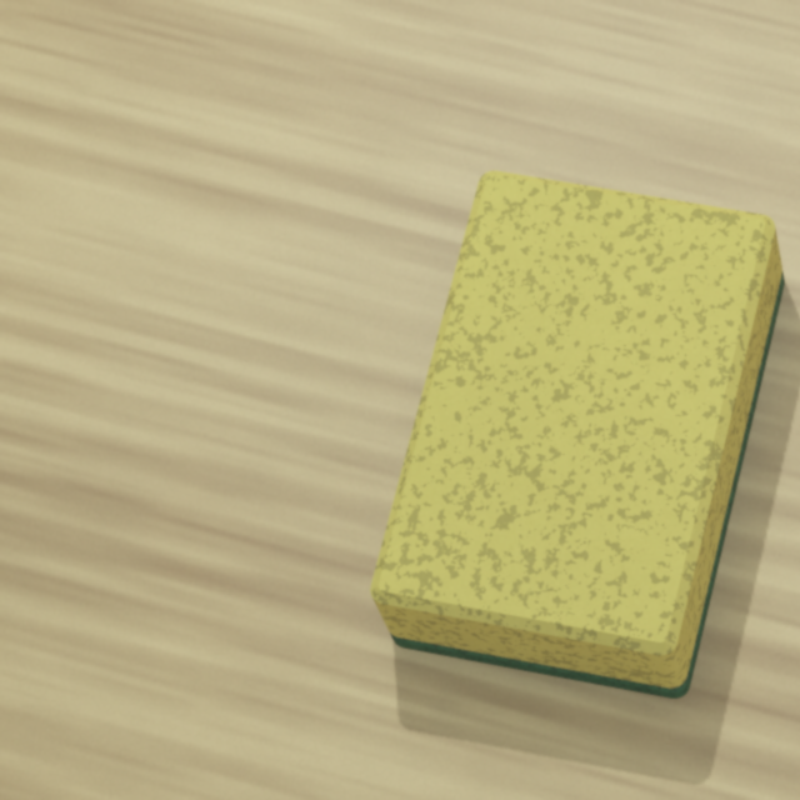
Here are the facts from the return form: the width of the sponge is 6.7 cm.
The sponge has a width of 6.7 cm.
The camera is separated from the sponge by 82.2 cm.
